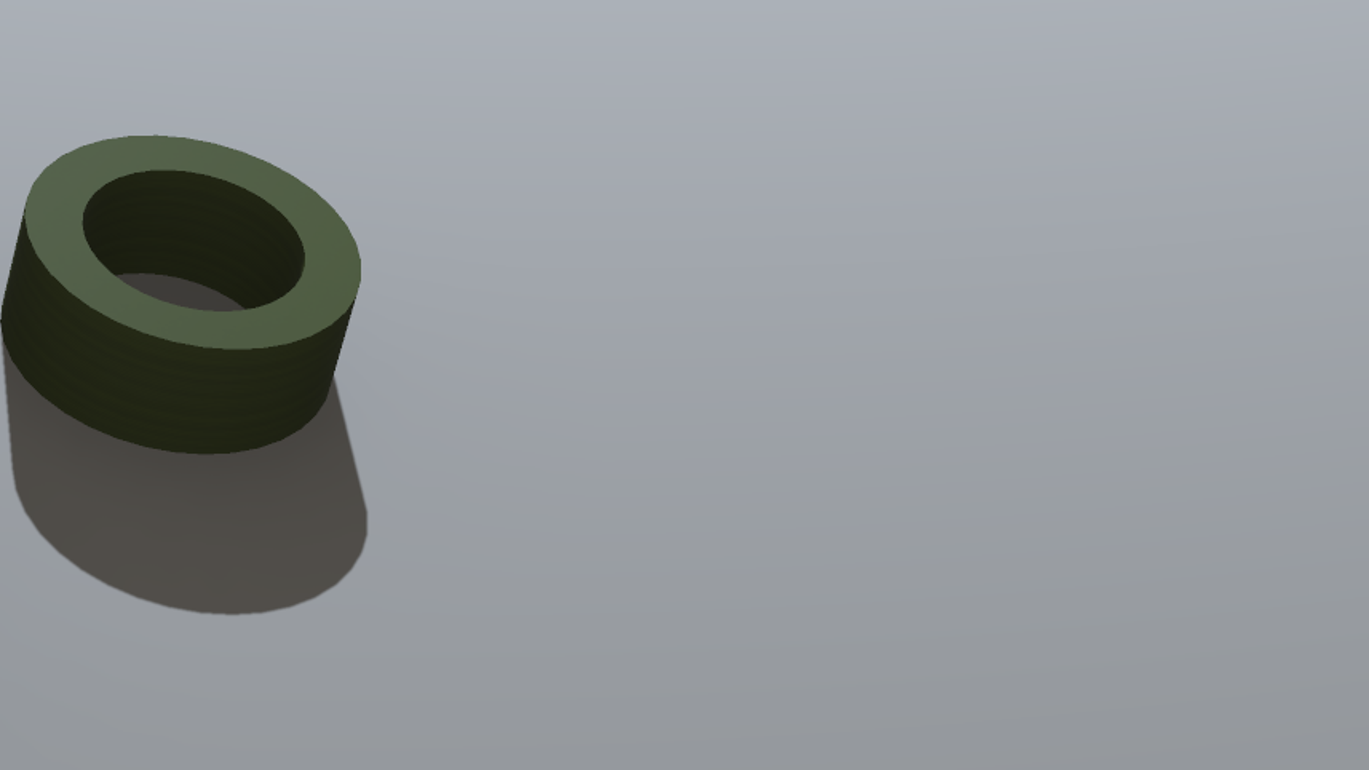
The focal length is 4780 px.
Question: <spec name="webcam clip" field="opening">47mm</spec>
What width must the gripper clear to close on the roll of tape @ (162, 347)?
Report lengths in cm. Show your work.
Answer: Depth ≈ 66.5 cm
Edges: (14, 247), (343, 341)
Apparent size = √((343 - 14)² + (341 - 247)²) = 342 px
Real size = depth · apparent size / focal length = 66.5 · 342 / 4780 = 4.8 cm
